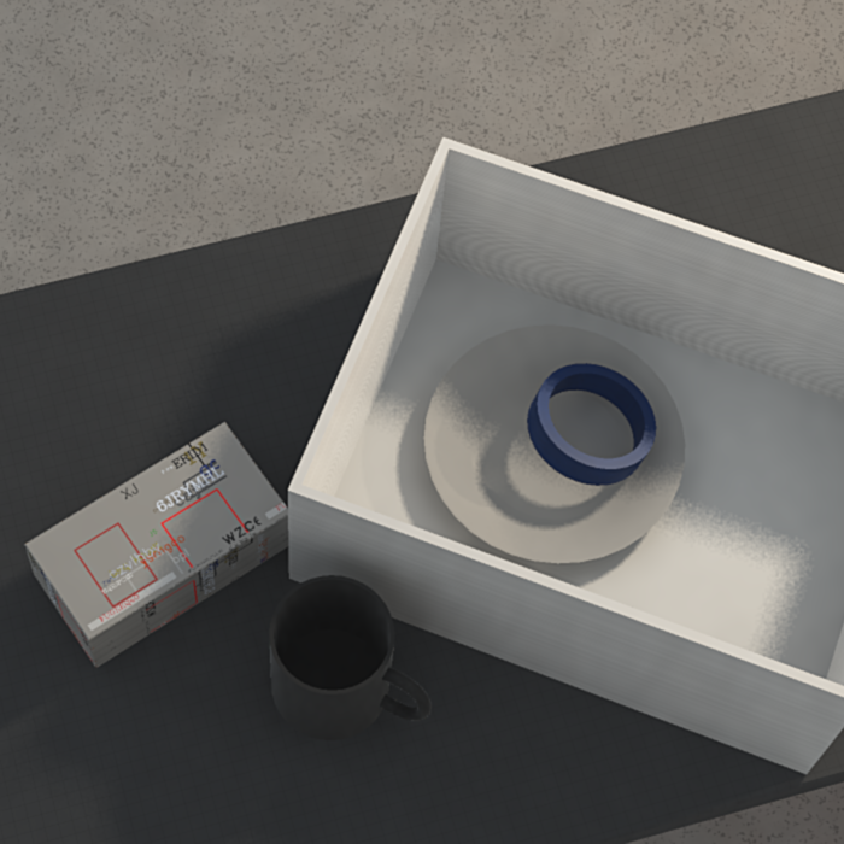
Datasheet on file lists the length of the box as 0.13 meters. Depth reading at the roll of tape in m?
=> 1.21 meters
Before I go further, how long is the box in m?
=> 0.13 meters
